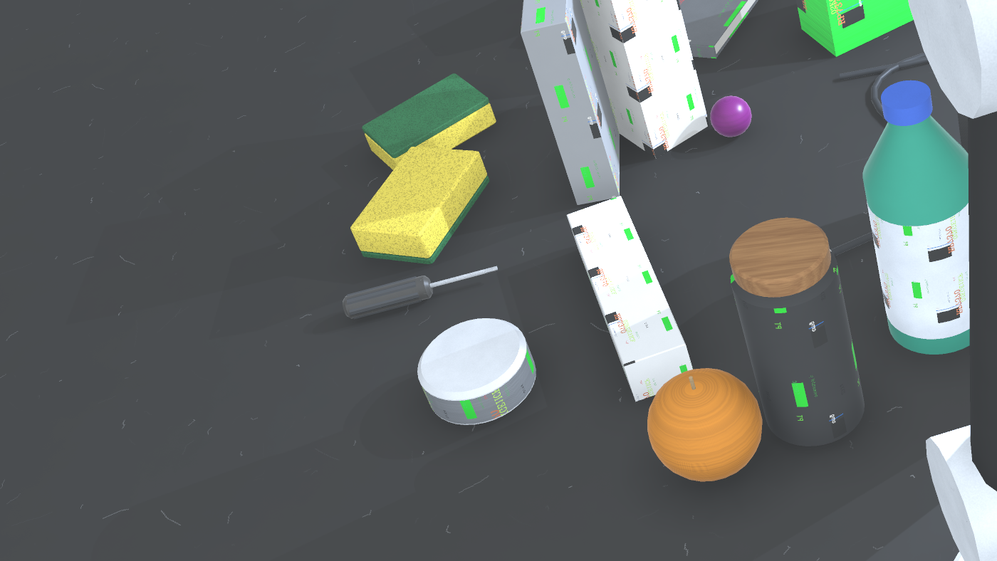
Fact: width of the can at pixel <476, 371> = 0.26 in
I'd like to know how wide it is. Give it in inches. That 0.26 in doesn't fit this picture. I'd estimate 3.3 in.
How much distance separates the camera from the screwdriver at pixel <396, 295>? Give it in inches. approx. 48.8 in
